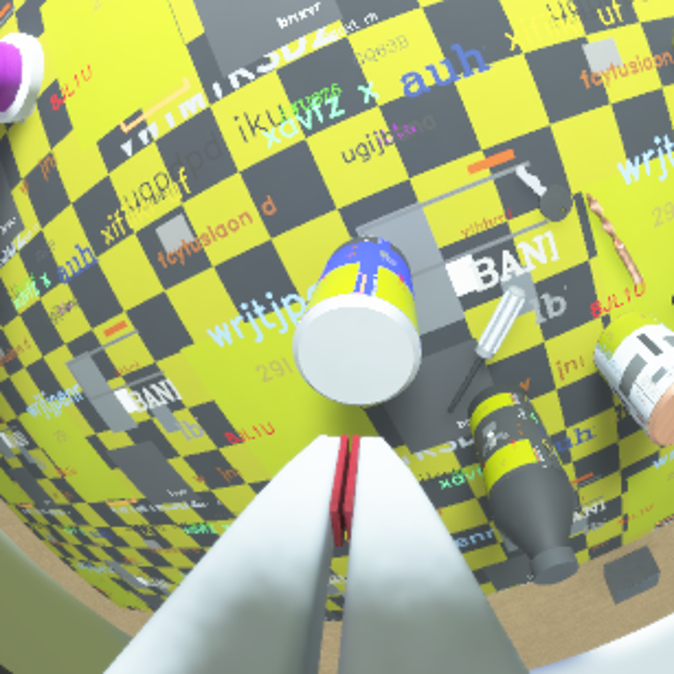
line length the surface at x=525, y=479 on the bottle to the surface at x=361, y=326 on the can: 162 mm
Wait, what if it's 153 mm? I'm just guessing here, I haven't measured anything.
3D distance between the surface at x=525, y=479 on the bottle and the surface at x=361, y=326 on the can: 162 mm
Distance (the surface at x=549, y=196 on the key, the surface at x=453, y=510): 356 mm
